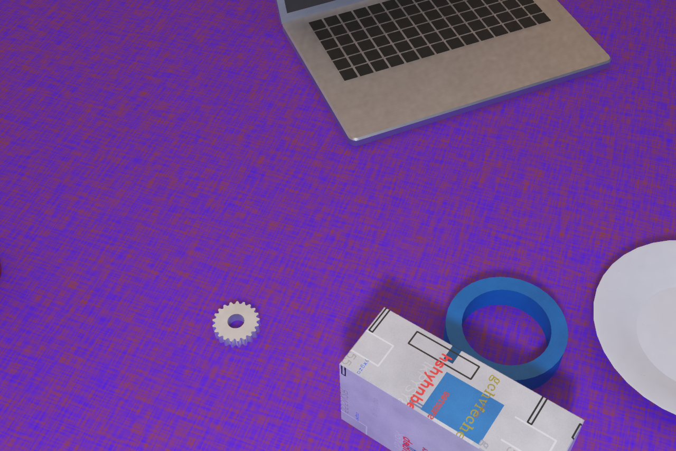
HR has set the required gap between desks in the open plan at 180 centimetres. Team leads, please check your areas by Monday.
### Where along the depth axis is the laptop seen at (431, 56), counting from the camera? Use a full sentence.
Seen from the camera, the laptop seen at (431, 56) lies at a depth of 97.5 centimetres.

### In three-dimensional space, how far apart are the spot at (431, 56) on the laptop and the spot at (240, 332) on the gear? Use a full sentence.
The distance from the spot at (431, 56) on the laptop to the spot at (240, 332) on the gear is 41 centimetres.

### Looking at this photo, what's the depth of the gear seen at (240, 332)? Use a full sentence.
The camera is separated from the gear seen at (240, 332) by 75.2 centimetres.

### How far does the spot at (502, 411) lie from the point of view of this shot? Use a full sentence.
The range from the camera to the spot at (502, 411) is 61.1 centimetres.

